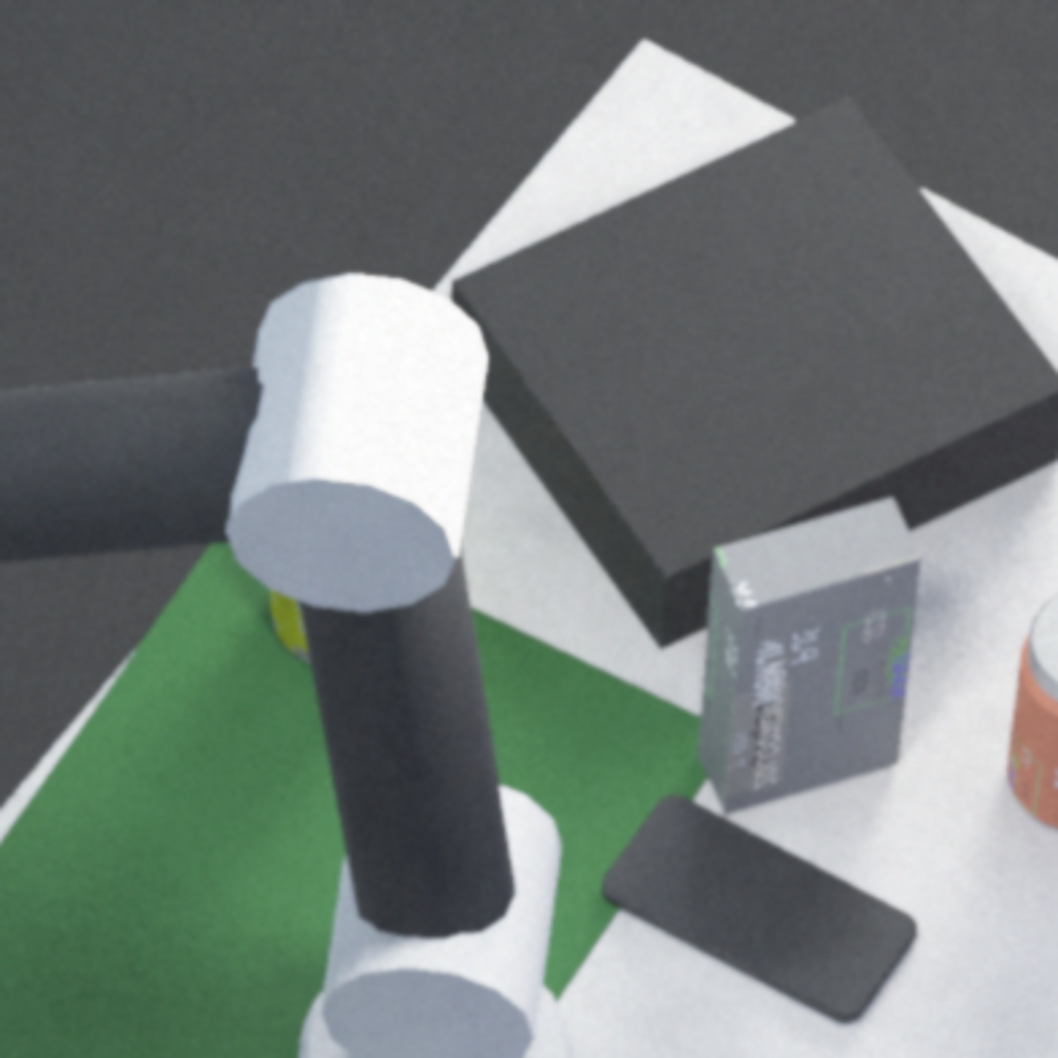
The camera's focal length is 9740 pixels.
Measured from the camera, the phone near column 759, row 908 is 4.71 m away.
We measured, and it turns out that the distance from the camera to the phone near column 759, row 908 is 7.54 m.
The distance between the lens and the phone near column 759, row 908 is 7.54 m.
